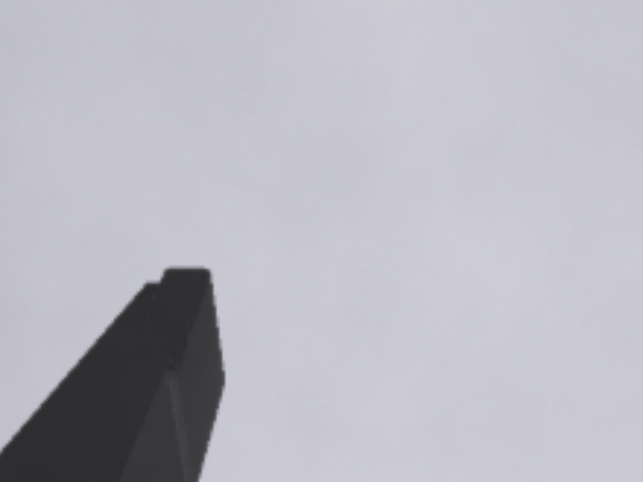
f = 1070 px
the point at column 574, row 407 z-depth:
270 mm
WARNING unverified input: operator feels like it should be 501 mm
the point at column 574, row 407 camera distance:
270 mm
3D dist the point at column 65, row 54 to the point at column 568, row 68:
120 mm
